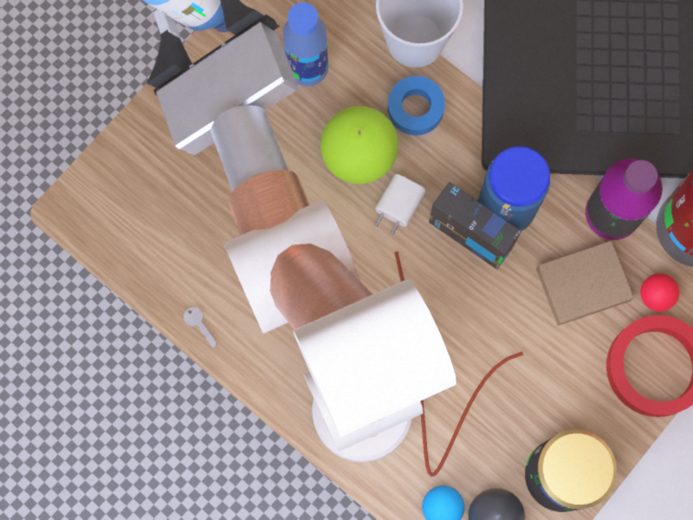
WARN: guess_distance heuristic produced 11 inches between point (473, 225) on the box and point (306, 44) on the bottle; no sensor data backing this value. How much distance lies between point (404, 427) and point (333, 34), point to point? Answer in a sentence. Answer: That's roughly 17.5 inches.
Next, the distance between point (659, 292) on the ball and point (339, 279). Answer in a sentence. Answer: That's roughly 20.9 inches.
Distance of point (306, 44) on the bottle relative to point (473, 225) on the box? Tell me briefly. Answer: 9.8 inches or so.
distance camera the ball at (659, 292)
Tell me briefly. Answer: About 52.2 inches.
